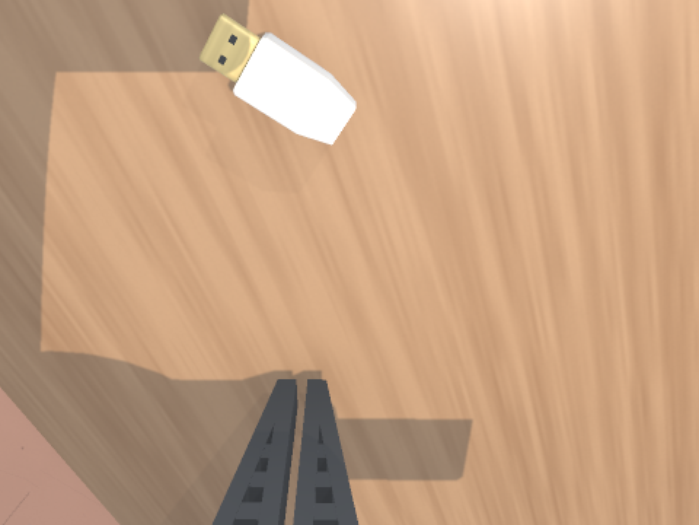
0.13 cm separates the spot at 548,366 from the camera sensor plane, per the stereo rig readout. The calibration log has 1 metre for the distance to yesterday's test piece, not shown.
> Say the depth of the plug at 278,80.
0.088 metres
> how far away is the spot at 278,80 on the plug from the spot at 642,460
0.131 metres
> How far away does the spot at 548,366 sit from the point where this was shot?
That 0.13 cm doesn't fit this picture. I'd estimate 0.128 metres.
